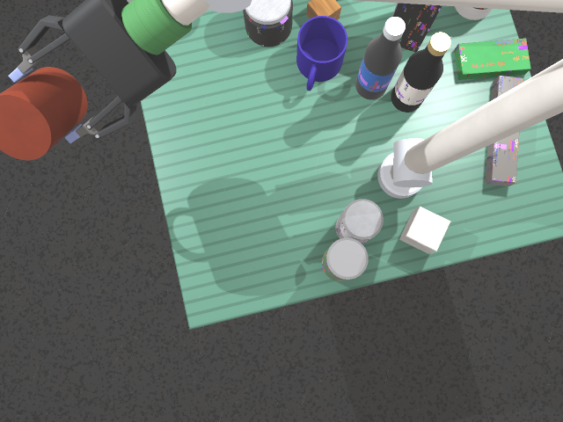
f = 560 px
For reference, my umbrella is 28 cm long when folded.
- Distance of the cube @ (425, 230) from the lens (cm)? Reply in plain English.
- Approximately 95.7 cm.
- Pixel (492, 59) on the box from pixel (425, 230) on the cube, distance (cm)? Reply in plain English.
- Around 35.2 cm, point to point.
